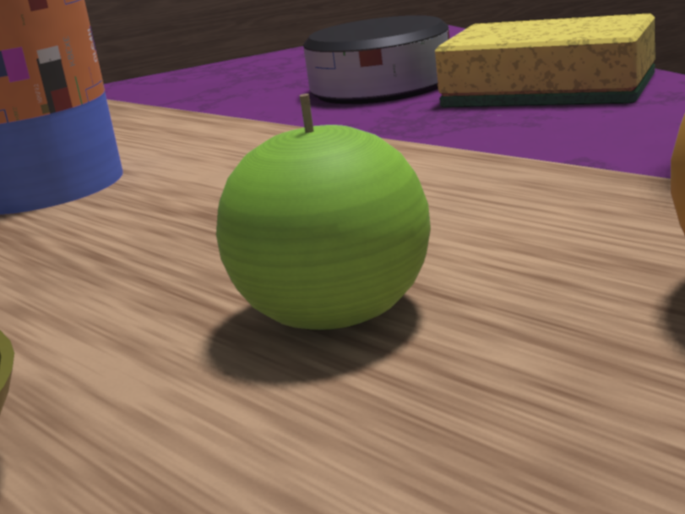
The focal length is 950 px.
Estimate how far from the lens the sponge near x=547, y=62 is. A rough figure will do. About 18 inches from the camera.
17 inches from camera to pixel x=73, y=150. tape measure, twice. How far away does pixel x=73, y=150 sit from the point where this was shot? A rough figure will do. According to the information above, 17 inches.
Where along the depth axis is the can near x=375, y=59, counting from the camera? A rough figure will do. 21 inches from the camera.
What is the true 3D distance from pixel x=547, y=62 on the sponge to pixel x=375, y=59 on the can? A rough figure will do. Straight line: 4 inches.
